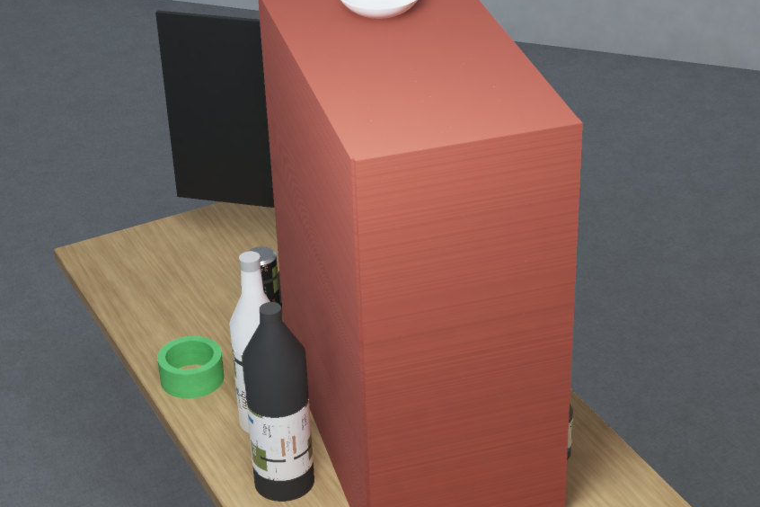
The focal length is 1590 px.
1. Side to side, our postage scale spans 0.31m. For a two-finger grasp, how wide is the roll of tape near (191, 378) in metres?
Around 0.1m
